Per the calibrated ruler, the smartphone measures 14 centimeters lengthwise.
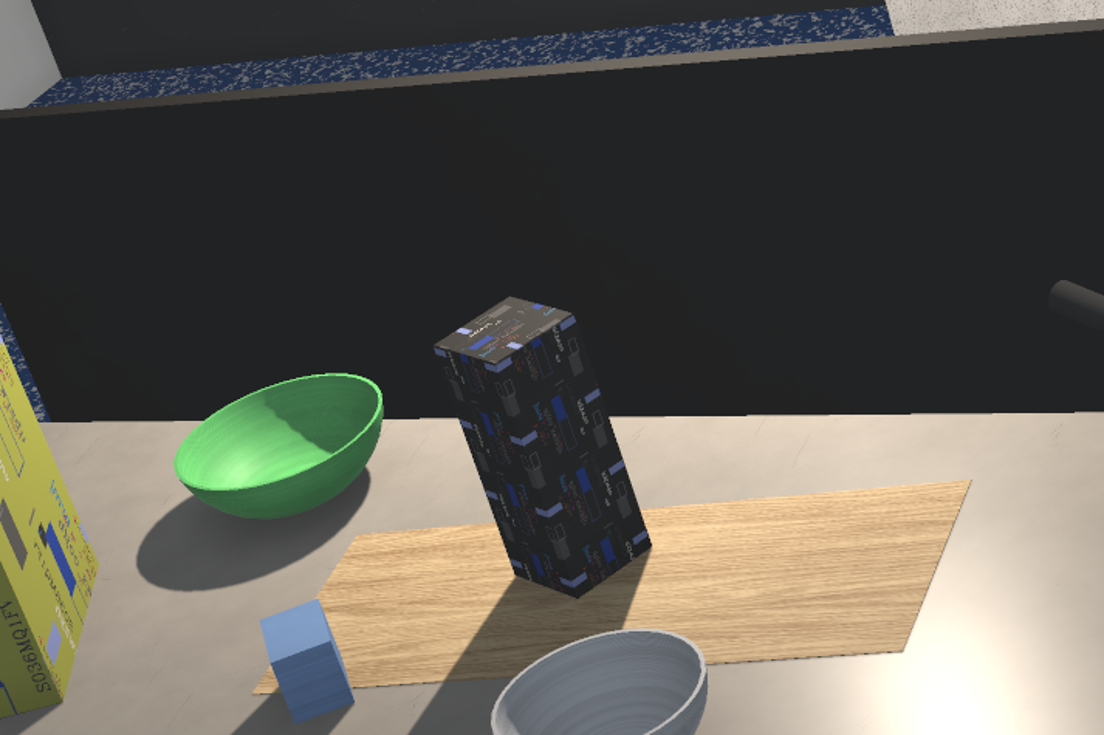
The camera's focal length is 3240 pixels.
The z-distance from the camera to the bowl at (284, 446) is 256 centimeters.
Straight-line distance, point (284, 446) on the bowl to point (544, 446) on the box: 42 centimeters.
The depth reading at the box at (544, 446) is 219 centimeters.
